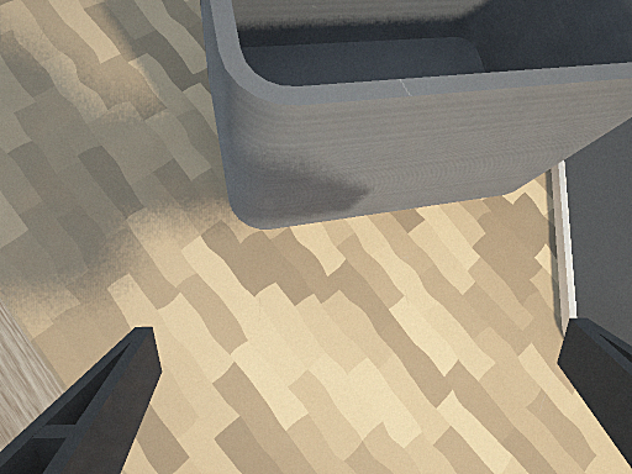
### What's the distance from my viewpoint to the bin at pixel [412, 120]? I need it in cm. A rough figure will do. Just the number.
11

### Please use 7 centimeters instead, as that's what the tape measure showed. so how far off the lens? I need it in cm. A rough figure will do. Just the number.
7

